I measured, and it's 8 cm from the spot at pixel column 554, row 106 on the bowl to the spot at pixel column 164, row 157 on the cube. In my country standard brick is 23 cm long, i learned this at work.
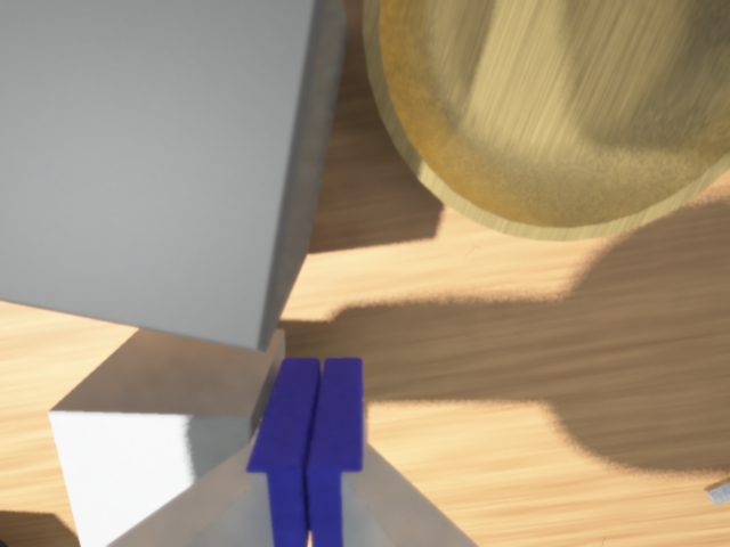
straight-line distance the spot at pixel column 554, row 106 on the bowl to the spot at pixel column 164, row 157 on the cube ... 8 cm
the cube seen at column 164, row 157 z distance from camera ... 5 cm
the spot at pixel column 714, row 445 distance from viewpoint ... 13 cm
